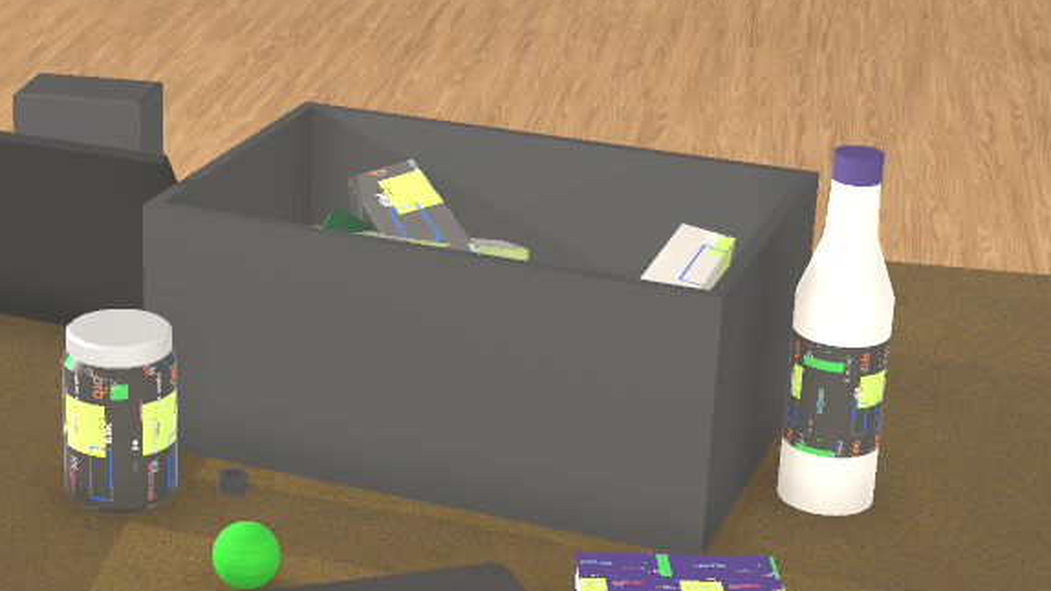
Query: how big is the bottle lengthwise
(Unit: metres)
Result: 0.24 meters
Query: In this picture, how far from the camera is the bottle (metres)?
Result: 1.43 meters
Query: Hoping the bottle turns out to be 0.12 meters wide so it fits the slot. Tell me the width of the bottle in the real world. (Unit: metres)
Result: 0.06 meters
